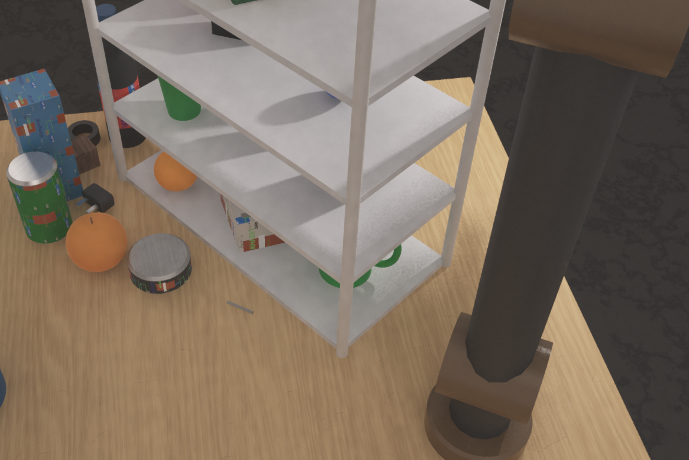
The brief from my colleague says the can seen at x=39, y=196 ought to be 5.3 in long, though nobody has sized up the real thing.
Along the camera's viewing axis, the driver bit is 44.8 in out.
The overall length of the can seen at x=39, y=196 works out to 5.2 in.
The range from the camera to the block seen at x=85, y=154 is 50.8 in.
